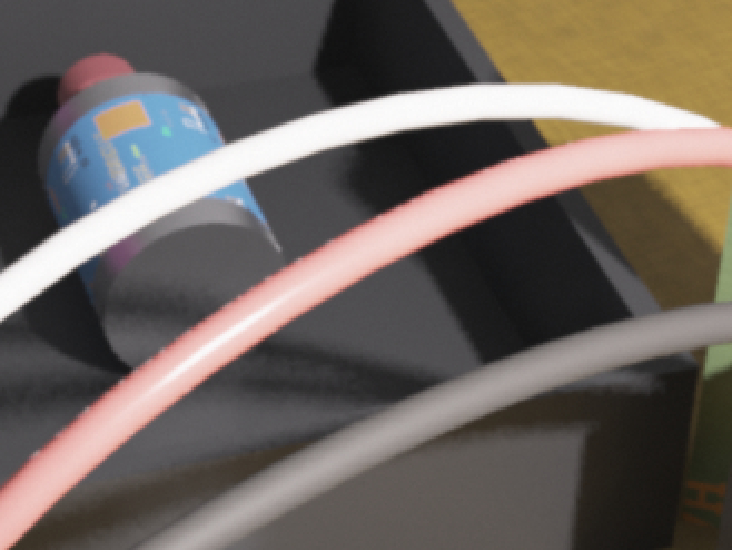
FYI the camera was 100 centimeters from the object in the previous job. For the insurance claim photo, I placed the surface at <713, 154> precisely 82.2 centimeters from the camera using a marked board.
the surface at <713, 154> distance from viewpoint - 82.2 centimeters.
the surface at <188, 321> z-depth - 127 centimeters.
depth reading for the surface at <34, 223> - 138.4 centimeters.
